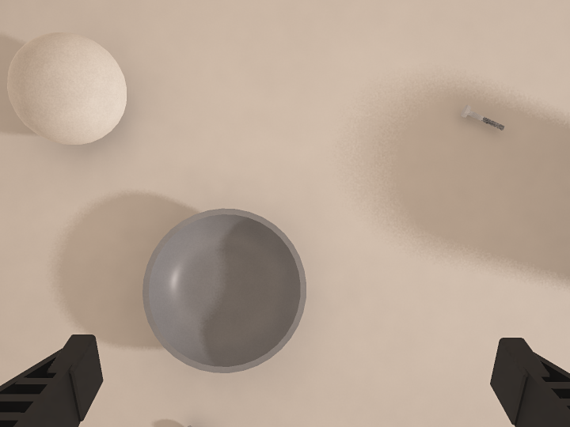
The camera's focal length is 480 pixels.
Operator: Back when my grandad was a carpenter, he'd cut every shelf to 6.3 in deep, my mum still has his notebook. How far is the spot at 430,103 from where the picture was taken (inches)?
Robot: ~11.1 in
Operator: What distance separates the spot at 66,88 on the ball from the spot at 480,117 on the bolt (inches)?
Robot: ~8.7 in
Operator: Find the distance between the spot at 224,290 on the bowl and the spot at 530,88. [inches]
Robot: ~8.6 in
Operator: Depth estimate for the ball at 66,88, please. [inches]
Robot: ~8.4 in
